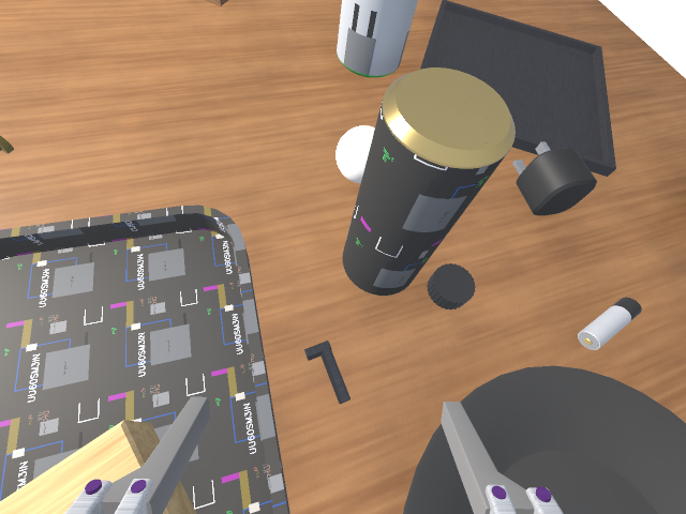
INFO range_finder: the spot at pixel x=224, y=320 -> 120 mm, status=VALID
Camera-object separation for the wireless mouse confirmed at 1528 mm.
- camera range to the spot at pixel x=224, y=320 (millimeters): 120
